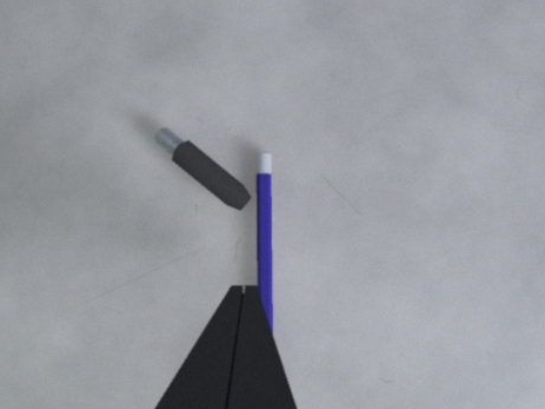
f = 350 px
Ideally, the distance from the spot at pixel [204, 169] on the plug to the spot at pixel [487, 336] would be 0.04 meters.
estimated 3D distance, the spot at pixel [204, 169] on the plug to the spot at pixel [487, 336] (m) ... 0.17
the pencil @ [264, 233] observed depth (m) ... 0.17
